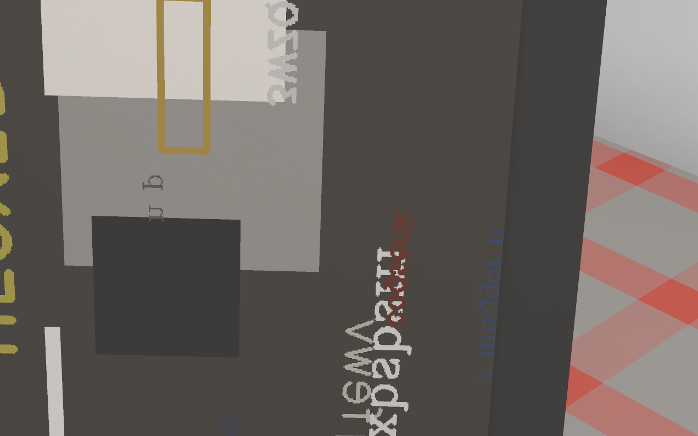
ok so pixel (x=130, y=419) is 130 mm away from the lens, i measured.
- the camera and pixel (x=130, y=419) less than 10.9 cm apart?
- No
